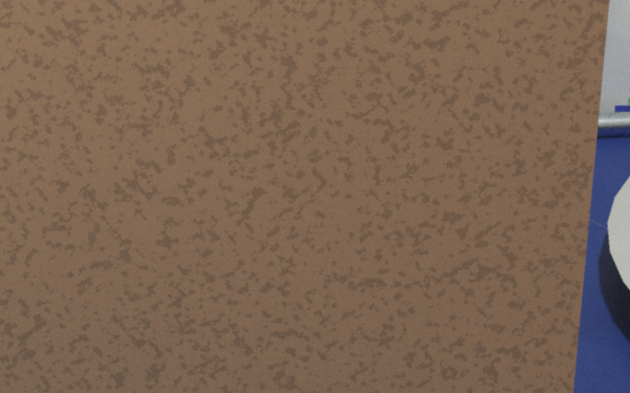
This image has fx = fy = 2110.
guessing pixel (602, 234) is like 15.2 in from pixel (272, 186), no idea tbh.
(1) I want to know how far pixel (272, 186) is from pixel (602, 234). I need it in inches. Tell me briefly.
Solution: roughly 11.4 in
